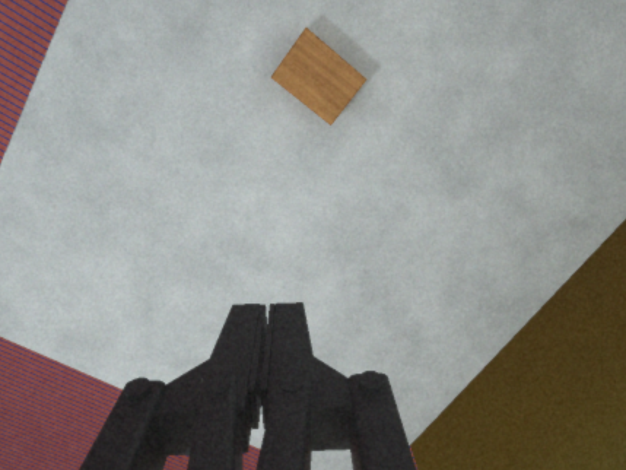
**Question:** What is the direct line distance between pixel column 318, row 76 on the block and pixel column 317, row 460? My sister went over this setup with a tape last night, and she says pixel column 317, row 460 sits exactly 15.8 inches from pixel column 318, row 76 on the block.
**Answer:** 15.8 inches, going by the figure you gave.

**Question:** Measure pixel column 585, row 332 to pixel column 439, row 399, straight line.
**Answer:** 7.7 inches

